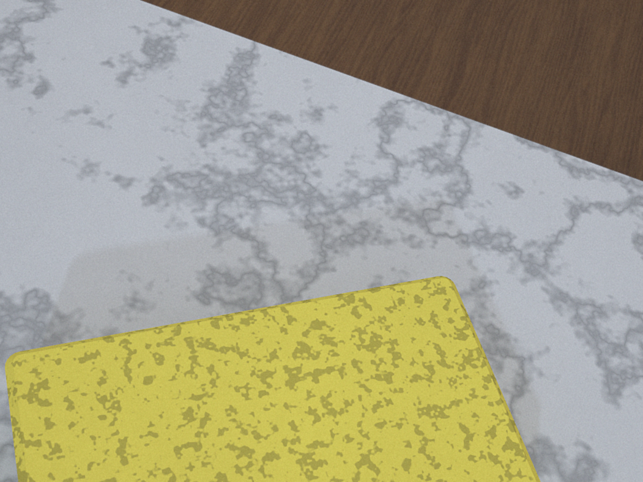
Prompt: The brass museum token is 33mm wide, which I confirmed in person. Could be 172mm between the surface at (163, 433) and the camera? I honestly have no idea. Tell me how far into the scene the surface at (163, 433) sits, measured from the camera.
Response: 203mm

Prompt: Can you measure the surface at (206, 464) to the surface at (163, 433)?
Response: 12mm

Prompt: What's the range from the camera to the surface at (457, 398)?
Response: 218mm

